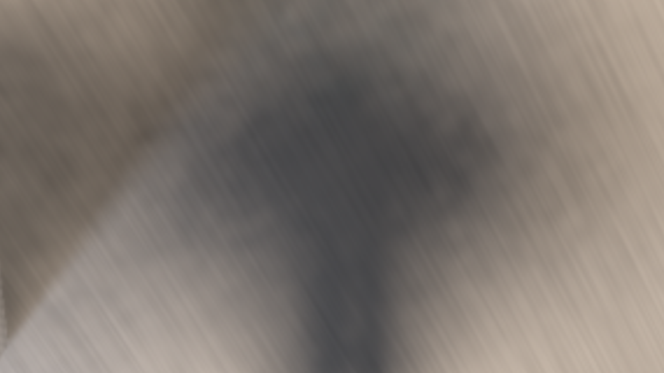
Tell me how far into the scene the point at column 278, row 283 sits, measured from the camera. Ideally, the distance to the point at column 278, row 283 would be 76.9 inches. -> Approx. 4.6 inches
